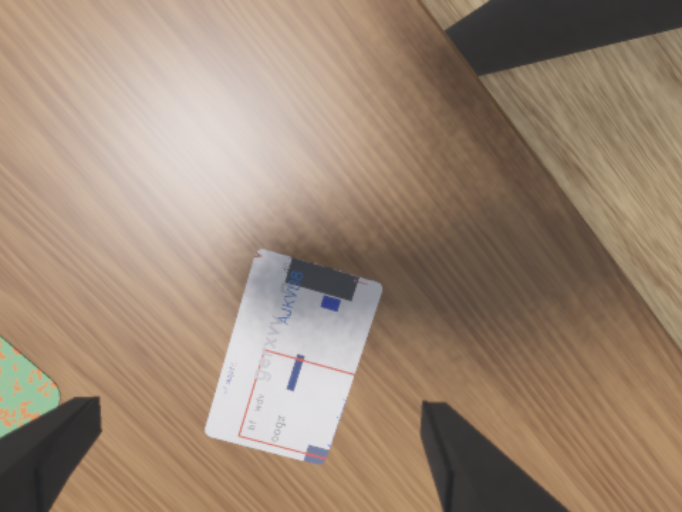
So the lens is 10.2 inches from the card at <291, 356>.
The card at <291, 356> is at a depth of 10.2 inches.
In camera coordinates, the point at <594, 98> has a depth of 42.3 inches.
